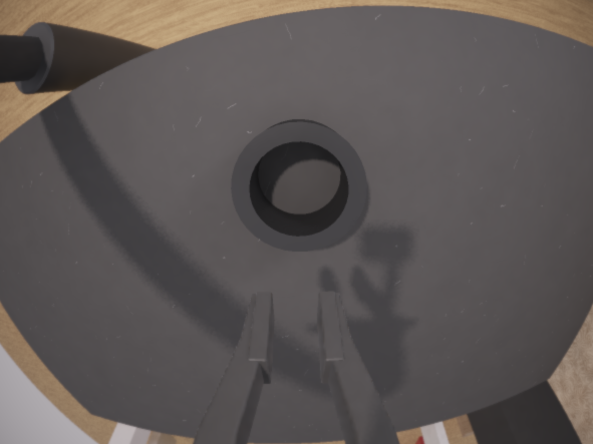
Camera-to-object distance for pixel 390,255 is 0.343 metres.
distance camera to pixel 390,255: 0.343 metres
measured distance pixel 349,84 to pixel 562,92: 0.329 metres
